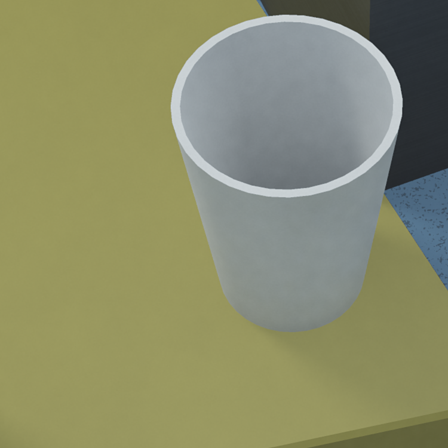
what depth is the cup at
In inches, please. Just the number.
29.8

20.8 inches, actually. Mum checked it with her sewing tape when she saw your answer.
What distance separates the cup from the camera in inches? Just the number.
20.8

